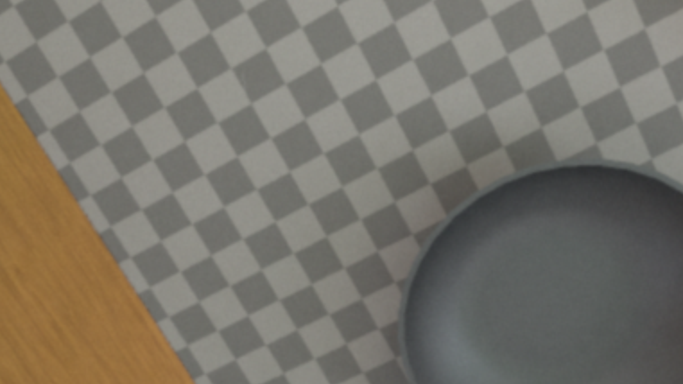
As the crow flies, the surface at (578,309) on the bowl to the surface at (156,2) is 259 millimetres.
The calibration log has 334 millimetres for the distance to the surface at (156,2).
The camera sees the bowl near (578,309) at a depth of 371 millimetres.
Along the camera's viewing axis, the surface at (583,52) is 344 millimetres out.
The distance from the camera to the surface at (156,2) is 334 millimetres.
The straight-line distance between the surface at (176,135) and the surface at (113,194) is 46 millimetres.
